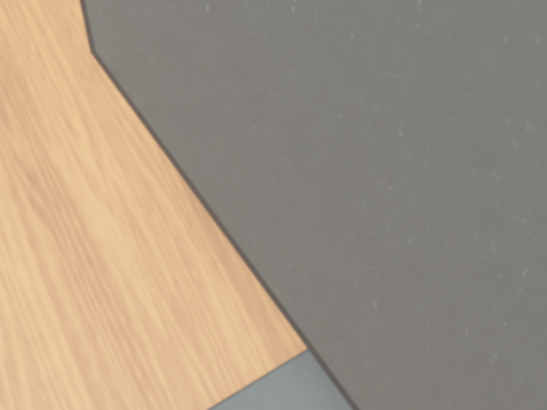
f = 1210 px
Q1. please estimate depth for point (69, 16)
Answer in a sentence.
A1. The camera is separated from point (69, 16) by 79 cm.

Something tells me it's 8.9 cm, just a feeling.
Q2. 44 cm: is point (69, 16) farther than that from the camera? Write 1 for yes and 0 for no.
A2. 1

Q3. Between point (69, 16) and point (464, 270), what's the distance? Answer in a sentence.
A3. Taking depth into account, point (69, 16) and point (464, 270) are 51.3 cm apart.

